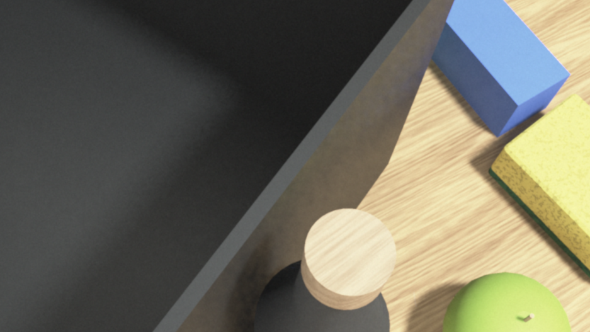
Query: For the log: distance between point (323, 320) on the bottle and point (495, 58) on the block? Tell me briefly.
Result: About 30.1cm, straight-line.
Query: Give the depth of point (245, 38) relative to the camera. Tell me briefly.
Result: Point (245, 38) sits about 48.6cm away.
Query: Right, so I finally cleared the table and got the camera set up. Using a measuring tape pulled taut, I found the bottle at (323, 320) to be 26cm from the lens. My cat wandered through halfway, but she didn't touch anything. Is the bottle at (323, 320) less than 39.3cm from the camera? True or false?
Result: true
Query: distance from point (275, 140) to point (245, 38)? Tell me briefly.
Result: Straight line: 7.3cm.
